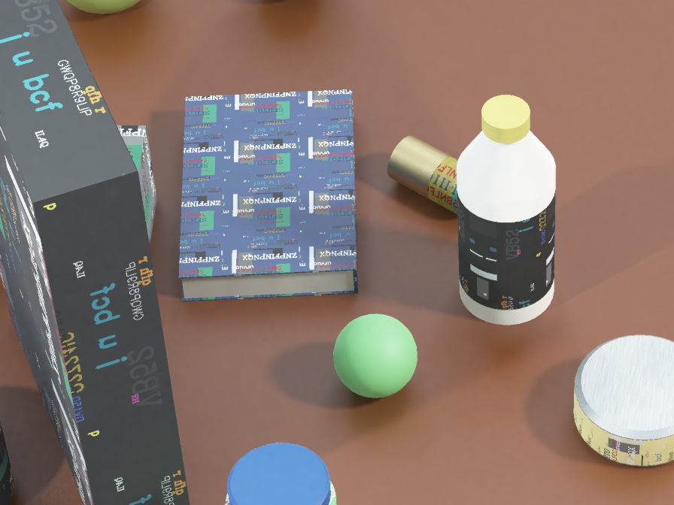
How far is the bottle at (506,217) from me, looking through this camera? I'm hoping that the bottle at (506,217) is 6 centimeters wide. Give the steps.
Real size ≈ 6.2 cm
Opposite edges: (457, 209), (554, 209)
Apparent size = 554 − 457 = 97 px
Focal length ≈ 2550 px
Depth = focal length × real size / apparent size = 2550 × 6.2 / 97 = 163.0 cm
